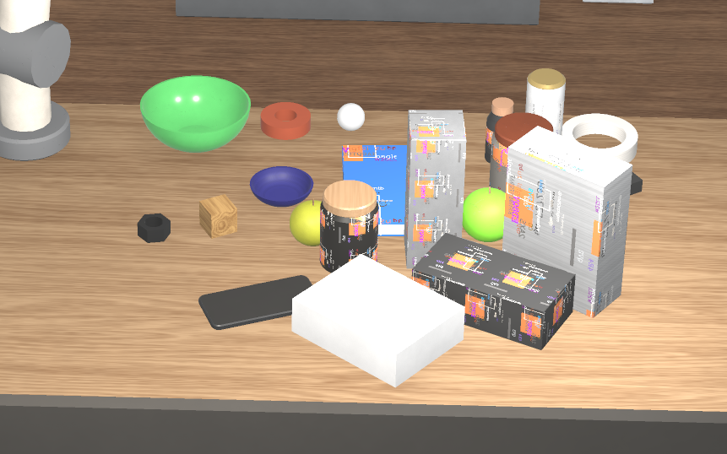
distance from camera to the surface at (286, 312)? ~3.35 meters
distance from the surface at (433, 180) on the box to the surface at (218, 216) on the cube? ~0.31 meters
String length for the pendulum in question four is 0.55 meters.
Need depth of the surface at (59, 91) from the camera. ~5.38 meters
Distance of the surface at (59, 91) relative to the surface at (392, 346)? ~2.3 meters
